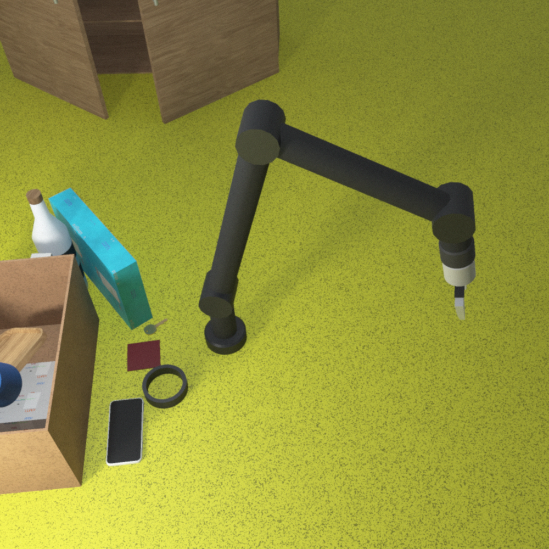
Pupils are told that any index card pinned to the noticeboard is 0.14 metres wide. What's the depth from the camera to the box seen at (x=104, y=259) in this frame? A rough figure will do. 1.4 metres.
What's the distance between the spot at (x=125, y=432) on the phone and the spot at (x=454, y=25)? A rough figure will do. 1.8 metres.
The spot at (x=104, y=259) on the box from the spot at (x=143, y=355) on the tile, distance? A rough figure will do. 0.2 metres.
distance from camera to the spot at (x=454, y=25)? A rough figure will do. 2.3 metres.
